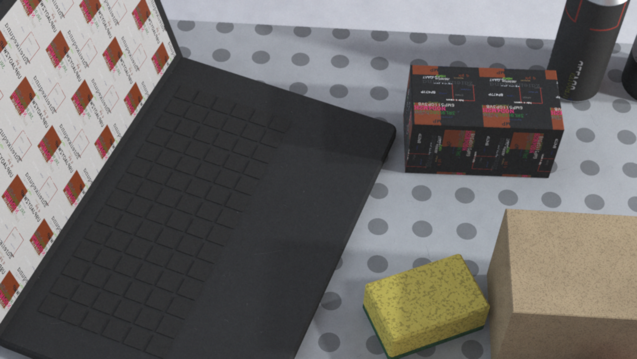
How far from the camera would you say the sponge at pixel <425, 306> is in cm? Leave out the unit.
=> 87.8
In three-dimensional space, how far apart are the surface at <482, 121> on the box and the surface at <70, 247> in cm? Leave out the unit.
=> 36.3
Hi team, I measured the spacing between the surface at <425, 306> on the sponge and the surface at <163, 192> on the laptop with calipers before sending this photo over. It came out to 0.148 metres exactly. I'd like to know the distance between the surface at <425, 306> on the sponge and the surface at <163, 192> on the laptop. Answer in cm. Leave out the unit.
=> 14.8
